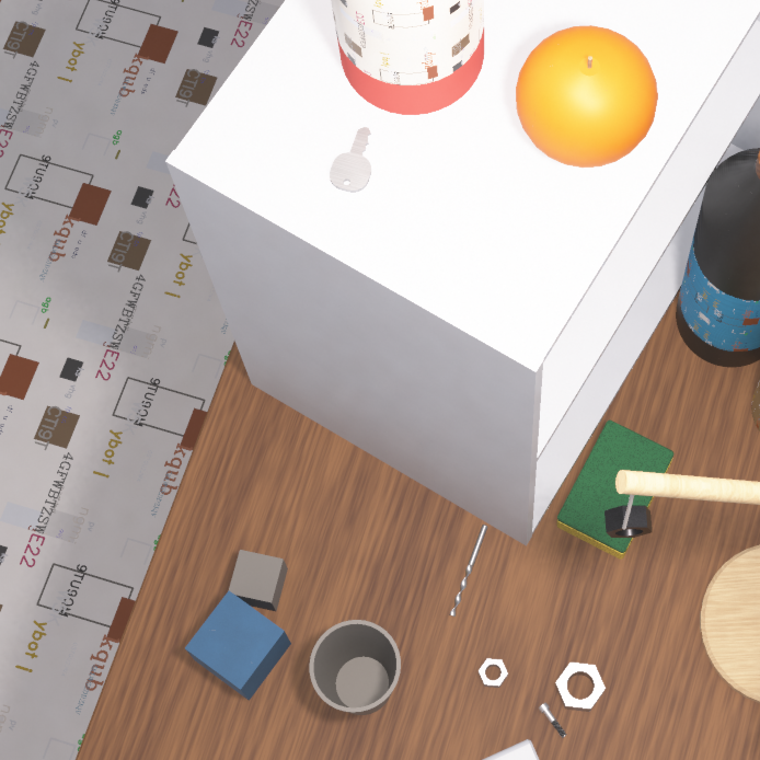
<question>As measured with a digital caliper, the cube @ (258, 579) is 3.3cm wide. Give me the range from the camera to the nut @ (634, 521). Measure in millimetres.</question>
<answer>Approximately 1009 mm.</answer>
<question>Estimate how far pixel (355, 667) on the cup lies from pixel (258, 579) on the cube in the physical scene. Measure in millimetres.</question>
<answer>Approximately 86 mm.</answer>
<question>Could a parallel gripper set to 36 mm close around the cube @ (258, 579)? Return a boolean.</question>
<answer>True</answer>
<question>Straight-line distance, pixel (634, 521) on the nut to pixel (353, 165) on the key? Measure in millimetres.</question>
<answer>Approximately 237 mm.</answer>
